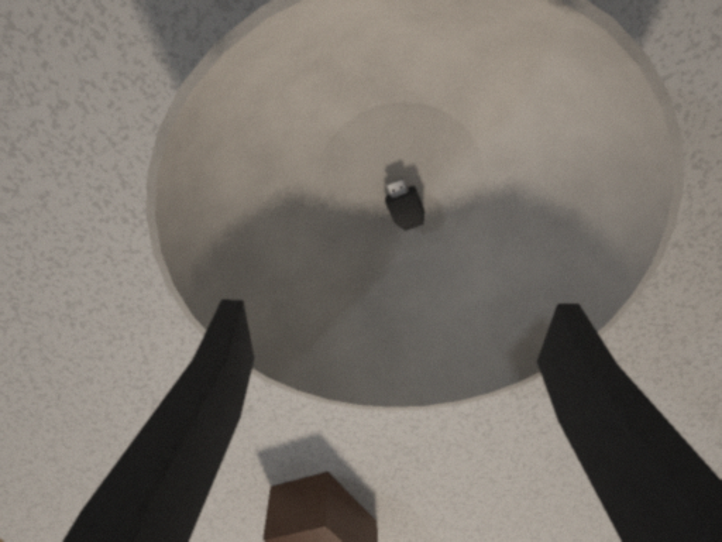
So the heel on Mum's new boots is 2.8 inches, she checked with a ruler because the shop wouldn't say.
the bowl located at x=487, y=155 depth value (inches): 8.1
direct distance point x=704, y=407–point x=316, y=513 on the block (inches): 10.8
